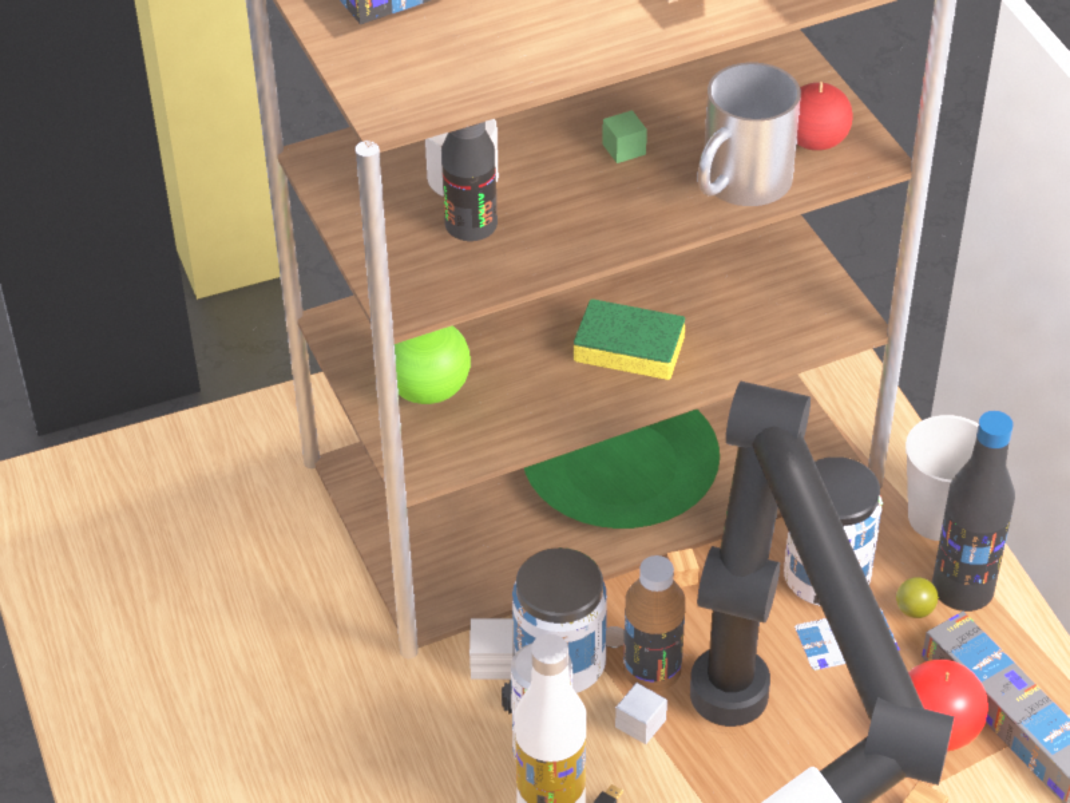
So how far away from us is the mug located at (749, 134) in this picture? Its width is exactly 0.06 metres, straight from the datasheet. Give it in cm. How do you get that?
Real span ≈ 6.0 cm, as given
Edges: (705, 129), (796, 139)
Span in pixels = sqrt((796 - 705)^2 + (139 - 129)^2) = 92 px
Focal length ≈ 2290 px
Distance from the camera = focal length * real span / span in pixels = 2290 * 6.0 / 92 = 149.3 cm
